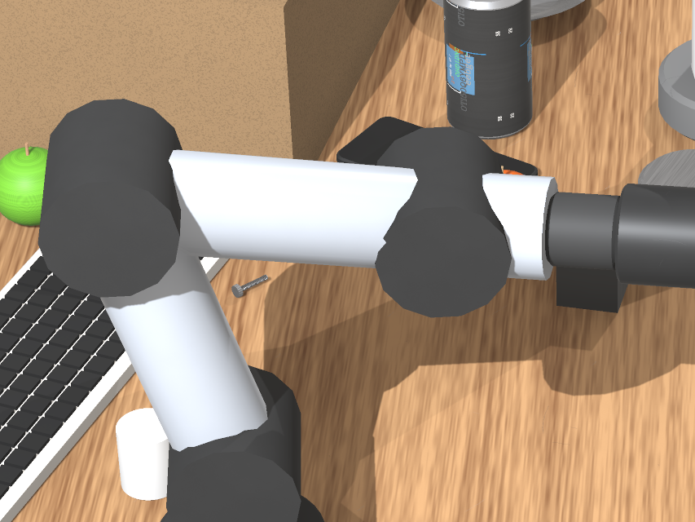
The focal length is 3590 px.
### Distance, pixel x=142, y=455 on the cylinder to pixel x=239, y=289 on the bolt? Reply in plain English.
~0.24 meters

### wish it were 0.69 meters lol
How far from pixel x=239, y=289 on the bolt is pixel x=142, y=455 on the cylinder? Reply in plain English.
It's about 0.24 meters.

